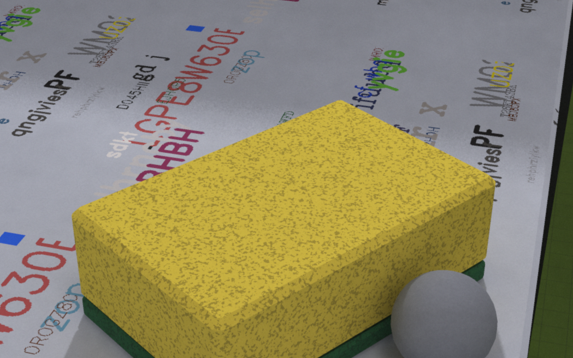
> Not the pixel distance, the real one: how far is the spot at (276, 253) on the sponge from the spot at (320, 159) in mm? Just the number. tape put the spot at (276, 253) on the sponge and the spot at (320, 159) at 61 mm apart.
61
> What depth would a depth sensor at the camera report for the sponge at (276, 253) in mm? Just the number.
335
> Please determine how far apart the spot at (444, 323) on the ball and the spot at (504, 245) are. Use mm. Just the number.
95
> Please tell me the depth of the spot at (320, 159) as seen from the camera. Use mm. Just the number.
385
